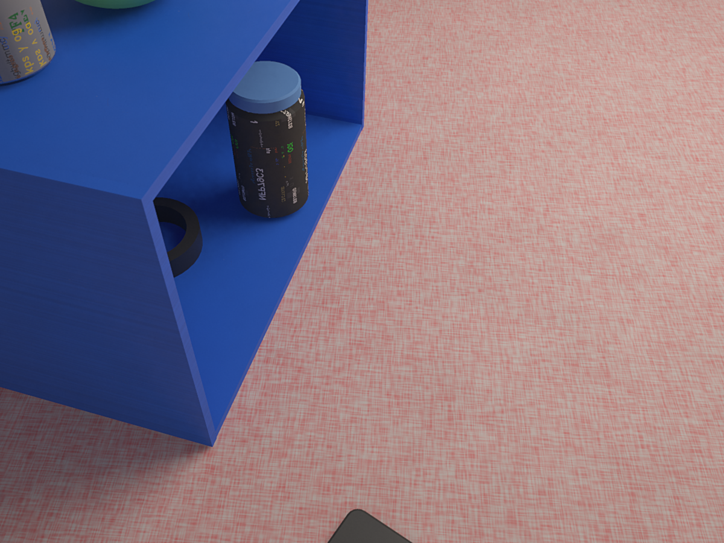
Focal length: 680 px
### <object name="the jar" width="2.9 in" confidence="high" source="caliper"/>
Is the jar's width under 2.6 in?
no

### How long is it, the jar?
6.3 in

